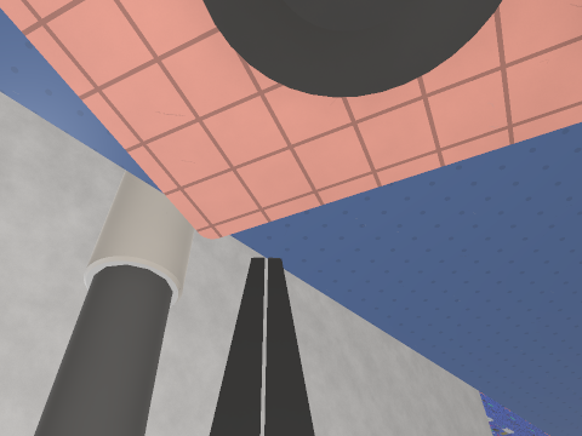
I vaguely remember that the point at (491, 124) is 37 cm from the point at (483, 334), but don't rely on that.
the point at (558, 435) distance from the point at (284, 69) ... 77 cm
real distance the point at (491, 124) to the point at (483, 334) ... 29 cm
